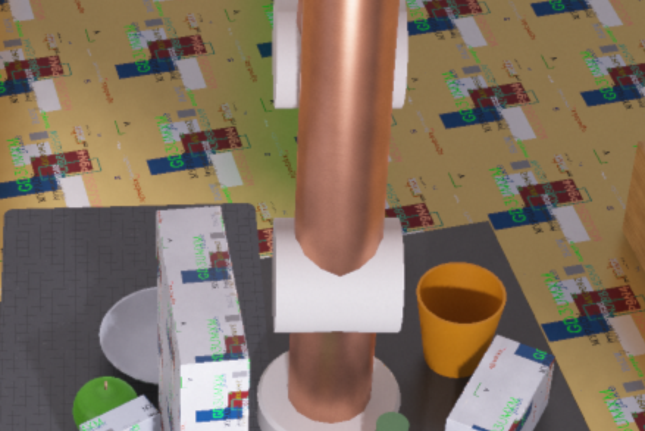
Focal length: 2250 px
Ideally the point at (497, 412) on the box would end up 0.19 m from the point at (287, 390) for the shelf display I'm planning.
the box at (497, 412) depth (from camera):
2.16 m
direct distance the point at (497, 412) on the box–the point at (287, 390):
0.21 m
